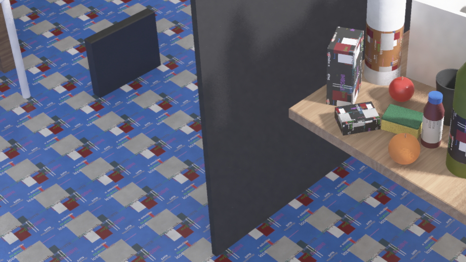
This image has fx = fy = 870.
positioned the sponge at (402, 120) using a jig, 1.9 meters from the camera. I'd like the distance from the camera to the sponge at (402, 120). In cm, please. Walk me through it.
Depth ≈ 190.0 cm (your figure)
Answer: 190.0 cm
